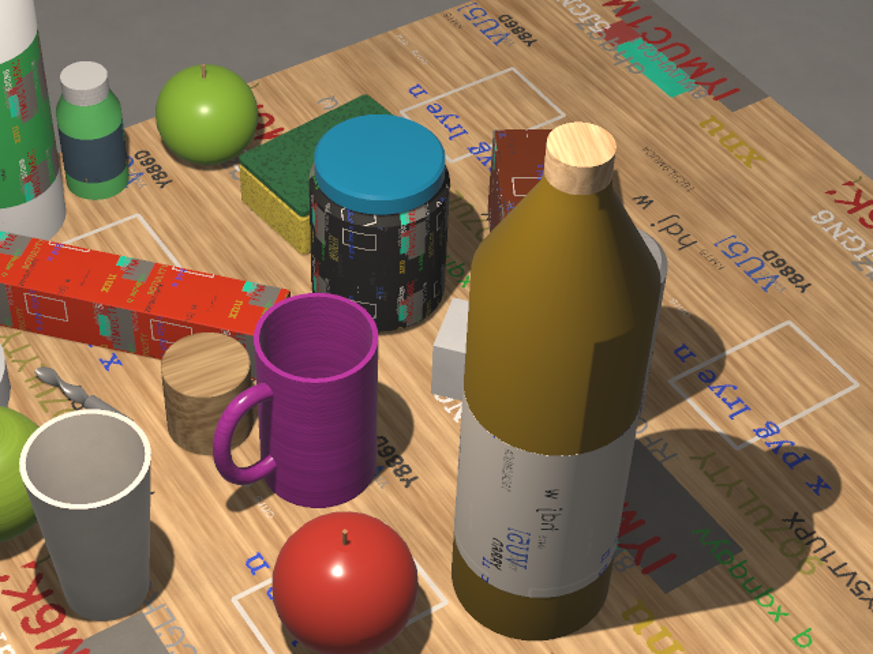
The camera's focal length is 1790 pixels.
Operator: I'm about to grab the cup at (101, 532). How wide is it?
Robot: approx. 5.7cm
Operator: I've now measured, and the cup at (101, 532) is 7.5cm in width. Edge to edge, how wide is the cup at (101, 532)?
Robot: 7.5cm
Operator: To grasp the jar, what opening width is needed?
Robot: approx. 10.8cm
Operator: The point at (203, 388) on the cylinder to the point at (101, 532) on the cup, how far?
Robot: approx. 18.2cm
